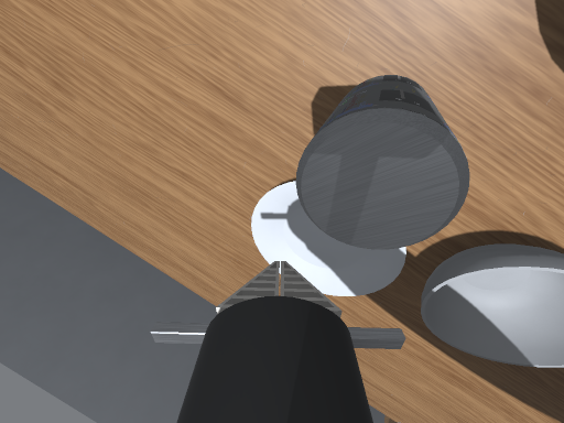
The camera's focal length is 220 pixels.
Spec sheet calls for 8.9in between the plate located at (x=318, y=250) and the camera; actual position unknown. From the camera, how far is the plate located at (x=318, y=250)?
11.3in.
